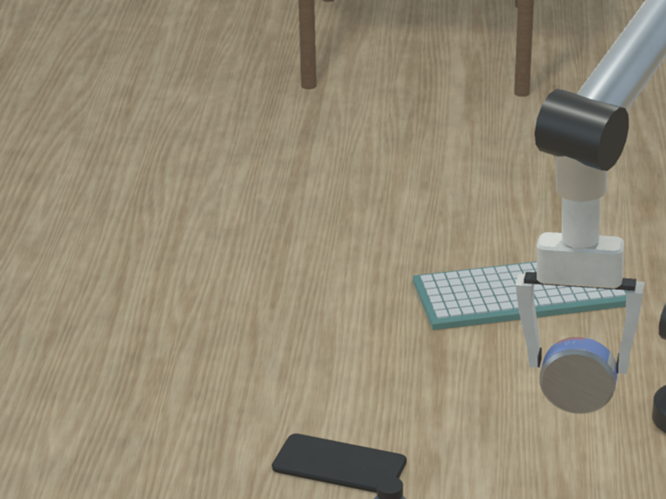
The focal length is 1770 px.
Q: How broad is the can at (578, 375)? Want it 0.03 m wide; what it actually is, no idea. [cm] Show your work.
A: Distance from the camera ≈ 195.3 cm
Edges: (541, 366), (615, 384)
Apparent size = √((615 − 541)² + (384 − 366)²) = 76 px
Actual size = distance from the camera × apparent size / focal length = 195.3 × 76 / 1770 = 8.4 cm
